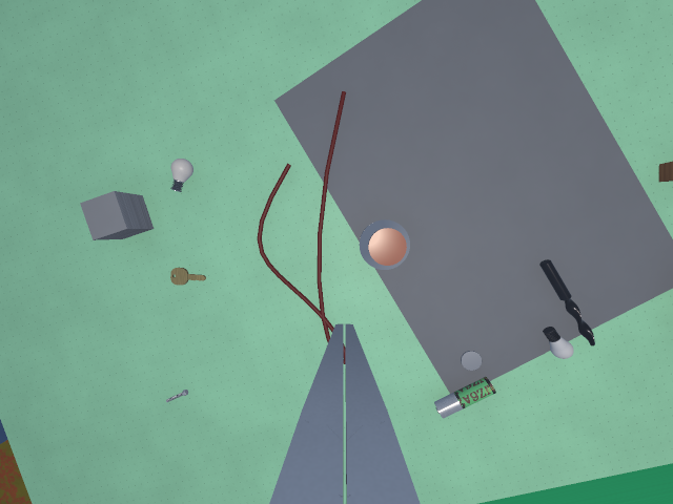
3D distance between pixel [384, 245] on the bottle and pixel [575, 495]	23.9 in.
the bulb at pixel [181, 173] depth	13.2 in.
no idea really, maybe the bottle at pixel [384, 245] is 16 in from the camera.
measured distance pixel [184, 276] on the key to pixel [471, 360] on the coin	13.7 in.
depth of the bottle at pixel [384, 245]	9.4 in.
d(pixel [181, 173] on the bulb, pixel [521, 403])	18.2 in.
